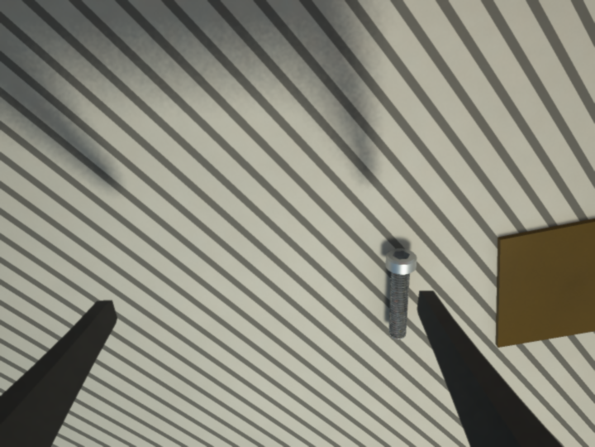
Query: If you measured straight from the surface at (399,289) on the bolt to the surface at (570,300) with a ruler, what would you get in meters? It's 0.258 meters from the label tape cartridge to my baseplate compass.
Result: 0.083 meters
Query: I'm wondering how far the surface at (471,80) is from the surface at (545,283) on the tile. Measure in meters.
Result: 0.098 meters
